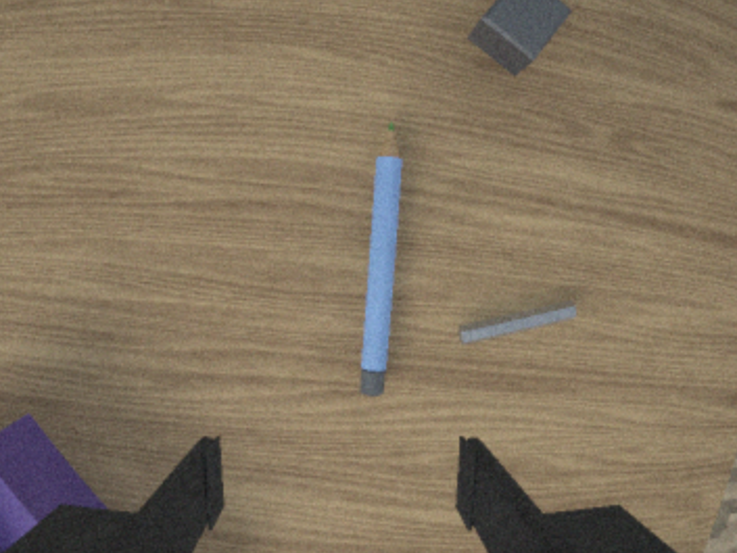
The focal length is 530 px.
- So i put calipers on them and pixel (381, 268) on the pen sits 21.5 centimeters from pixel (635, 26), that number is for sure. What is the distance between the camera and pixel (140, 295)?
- 26 centimeters
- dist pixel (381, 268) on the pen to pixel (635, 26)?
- 21.5 centimeters
